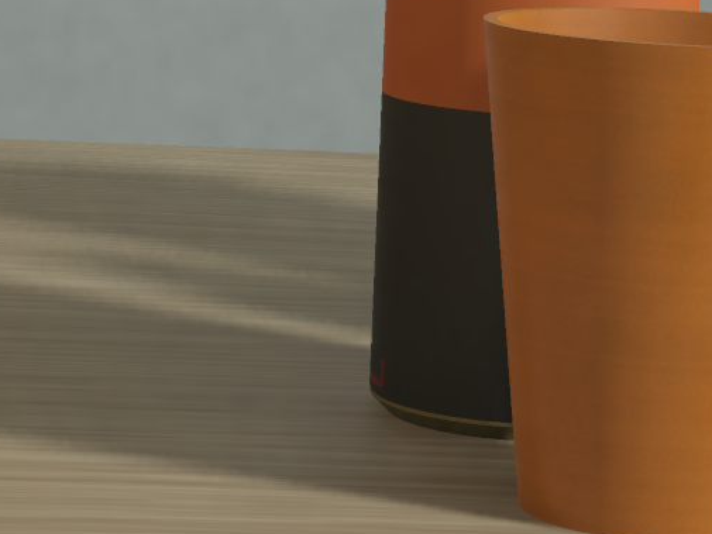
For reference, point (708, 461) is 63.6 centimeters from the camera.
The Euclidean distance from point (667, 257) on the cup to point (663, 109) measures 3 centimeters.
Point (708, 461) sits 63.6 centimeters from the camera.
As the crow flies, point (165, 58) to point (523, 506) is 317.6 centimeters.
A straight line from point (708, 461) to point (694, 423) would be 0.9 centimeters long.
